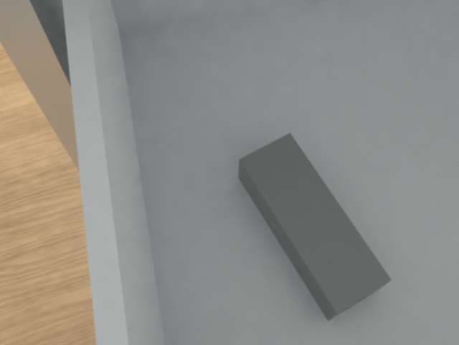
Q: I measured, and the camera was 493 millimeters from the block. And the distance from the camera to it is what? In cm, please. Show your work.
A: Distance from the camera ≈ 49.3 cm (from the question)
So the depth is 49.3 cm.
